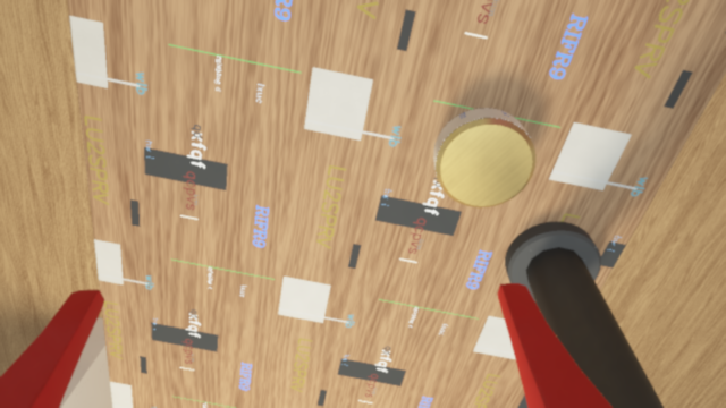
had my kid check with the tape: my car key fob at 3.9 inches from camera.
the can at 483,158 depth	15.9 inches.
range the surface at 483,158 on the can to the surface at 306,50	6.9 inches.
